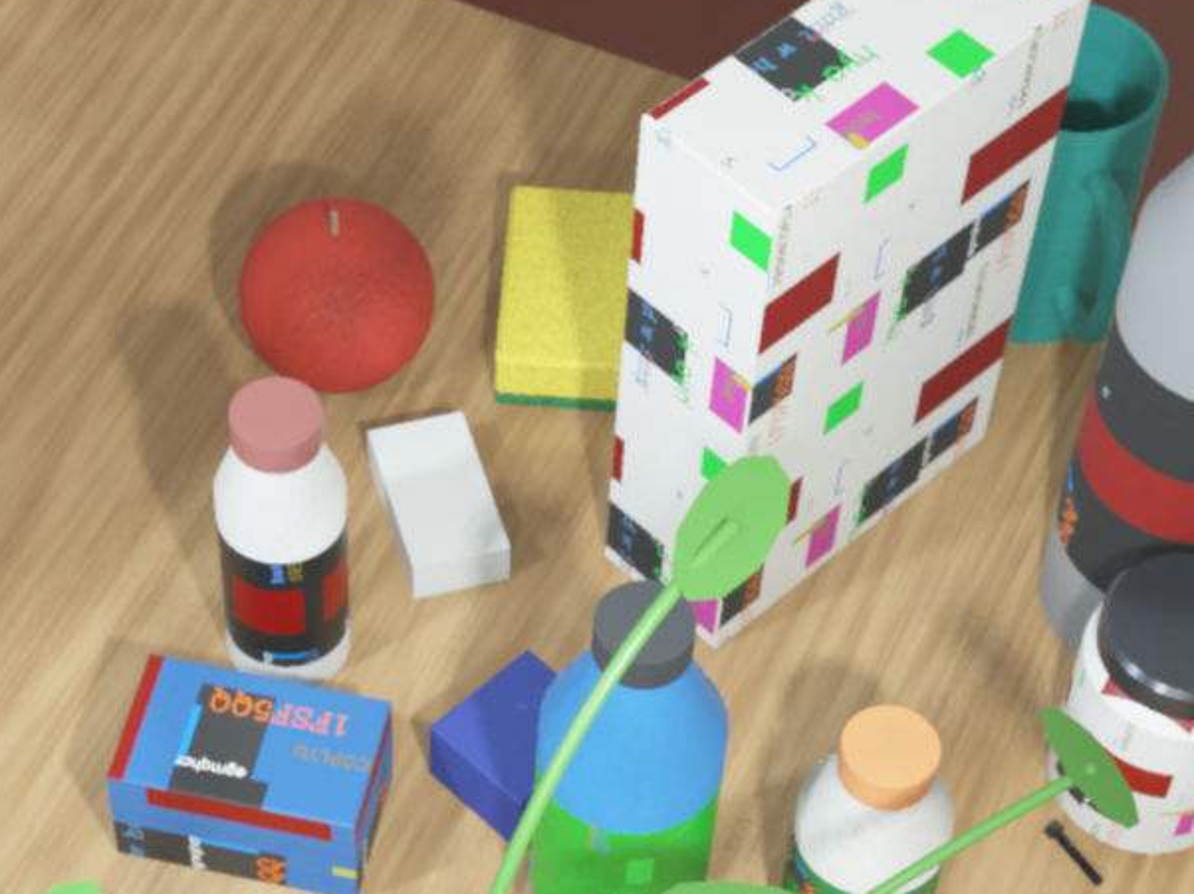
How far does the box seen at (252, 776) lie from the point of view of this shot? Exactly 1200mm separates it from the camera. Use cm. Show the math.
Distance from the camera ≈ 120.0 cm (from the question)
No estimate is needed, so the answer is 120.0 cm.
